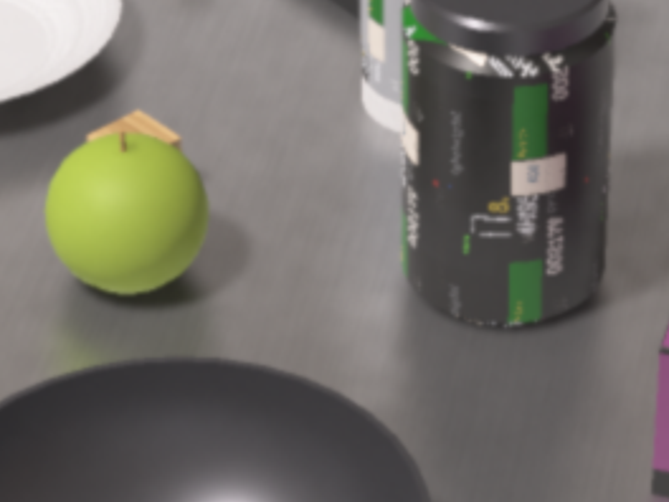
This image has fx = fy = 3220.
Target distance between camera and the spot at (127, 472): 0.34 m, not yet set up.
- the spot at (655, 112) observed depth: 1.43 m
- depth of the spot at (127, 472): 1.2 m
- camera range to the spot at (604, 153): 1.28 m
